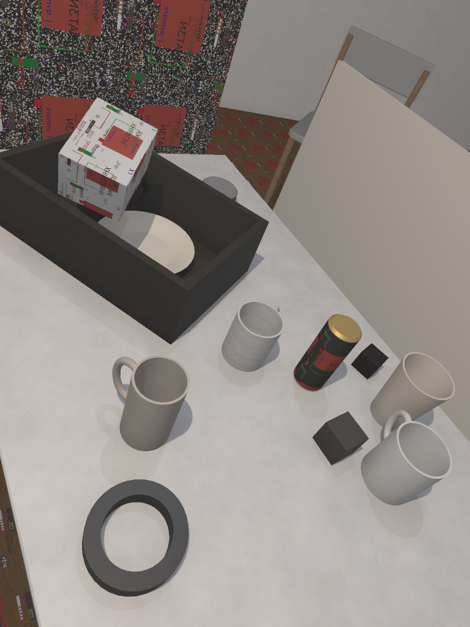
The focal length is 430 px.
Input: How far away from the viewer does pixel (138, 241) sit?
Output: approximately 79.8 centimeters
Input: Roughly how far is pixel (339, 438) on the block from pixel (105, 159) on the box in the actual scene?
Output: approximately 51.8 centimeters
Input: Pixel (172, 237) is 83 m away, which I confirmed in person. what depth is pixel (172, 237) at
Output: About 82.6 centimeters, going by the photo. Is 83 m a typo?
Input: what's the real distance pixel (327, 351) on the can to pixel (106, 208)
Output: approximately 40.9 centimeters
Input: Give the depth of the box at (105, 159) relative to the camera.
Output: approximately 62.5 centimeters
